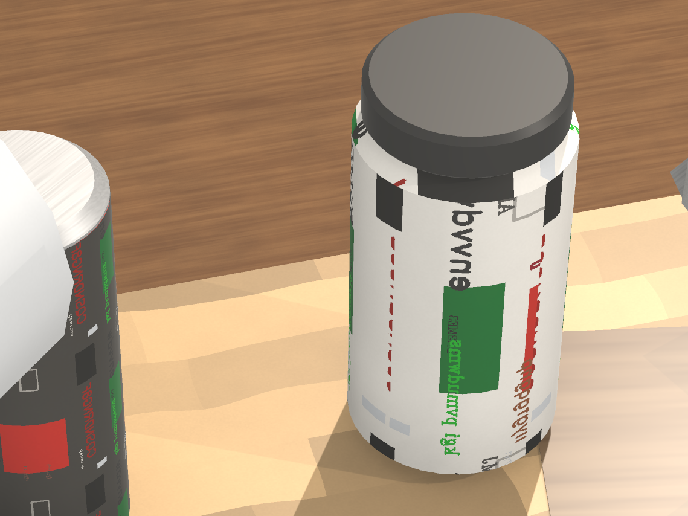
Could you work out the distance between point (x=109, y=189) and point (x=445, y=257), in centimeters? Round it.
10 centimetres
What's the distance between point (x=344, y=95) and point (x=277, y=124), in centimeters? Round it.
7 centimetres
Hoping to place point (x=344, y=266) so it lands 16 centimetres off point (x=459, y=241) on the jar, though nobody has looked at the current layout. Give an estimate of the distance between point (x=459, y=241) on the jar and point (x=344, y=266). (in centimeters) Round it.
15 centimetres
